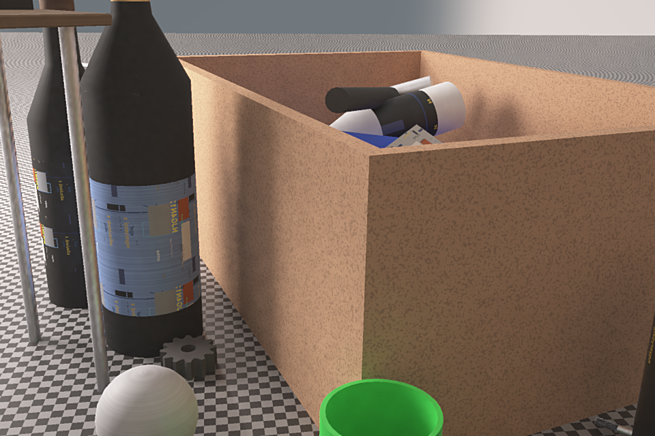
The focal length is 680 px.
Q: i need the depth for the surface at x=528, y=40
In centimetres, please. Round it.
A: about 462 centimetres
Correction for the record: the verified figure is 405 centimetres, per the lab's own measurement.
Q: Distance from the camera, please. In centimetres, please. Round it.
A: 405 centimetres
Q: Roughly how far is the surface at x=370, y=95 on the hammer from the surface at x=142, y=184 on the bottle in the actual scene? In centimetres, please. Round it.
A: about 25 centimetres
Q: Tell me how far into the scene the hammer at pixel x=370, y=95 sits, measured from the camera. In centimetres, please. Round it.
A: about 64 centimetres
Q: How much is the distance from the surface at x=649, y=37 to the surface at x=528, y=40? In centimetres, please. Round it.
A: about 103 centimetres
